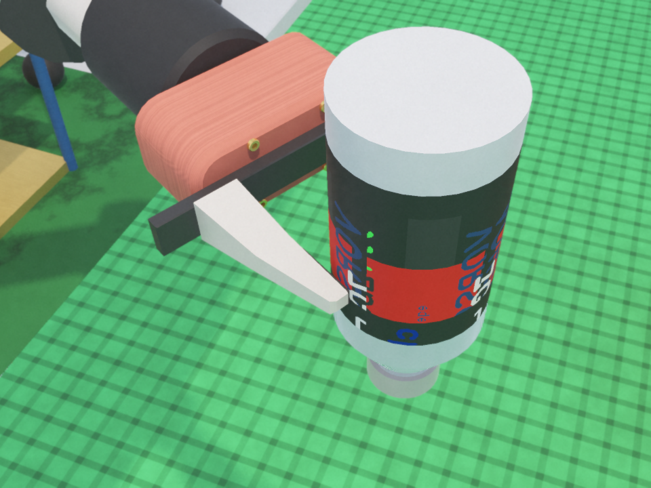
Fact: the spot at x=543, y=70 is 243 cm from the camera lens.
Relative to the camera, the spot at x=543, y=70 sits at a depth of 243 cm.
